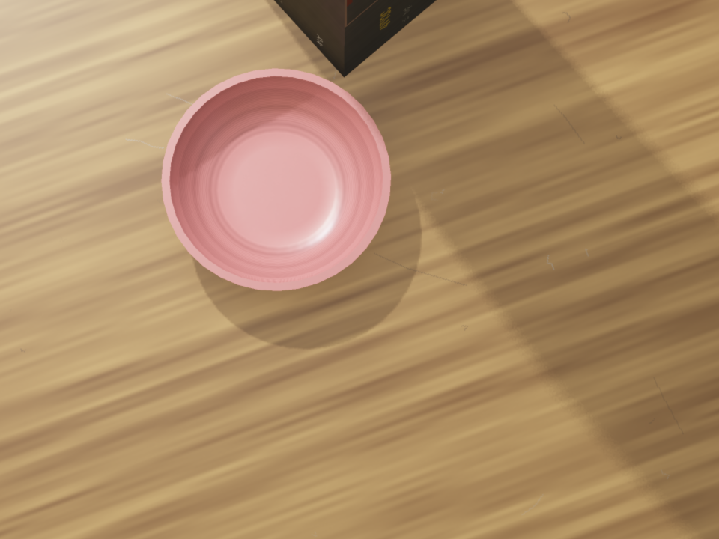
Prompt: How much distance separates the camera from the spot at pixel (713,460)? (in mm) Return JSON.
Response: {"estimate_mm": 945}

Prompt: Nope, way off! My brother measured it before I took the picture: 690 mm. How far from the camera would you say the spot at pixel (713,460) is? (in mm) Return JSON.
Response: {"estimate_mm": 690}

